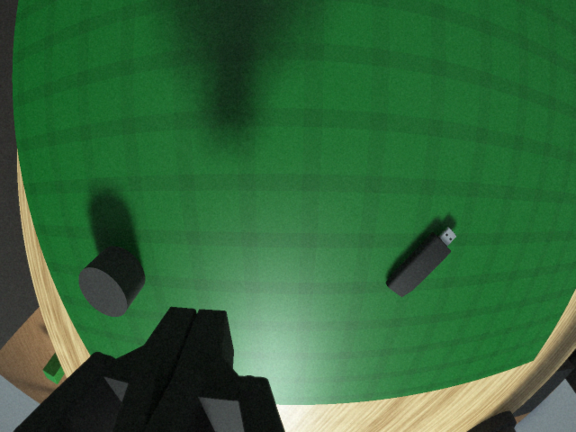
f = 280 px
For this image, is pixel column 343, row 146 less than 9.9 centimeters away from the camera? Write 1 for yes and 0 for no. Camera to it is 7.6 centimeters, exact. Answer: 1
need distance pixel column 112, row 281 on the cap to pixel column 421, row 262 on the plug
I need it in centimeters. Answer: 10.3 centimeters.
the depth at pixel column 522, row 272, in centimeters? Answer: 9.3 centimeters.
